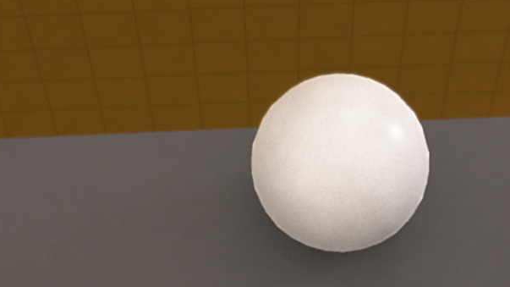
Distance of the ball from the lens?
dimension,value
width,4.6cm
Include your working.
Real span ≈ 4.6 cm (your figure)
Edges: (251, 162), (428, 162)
Apparent span = 428 − 251 = 177 px
Focal length ≈ 1210 px
Depth = focal length × real span ÷ apparent span = 1210 × 4.6 ÷ 177 = 31.4 cm
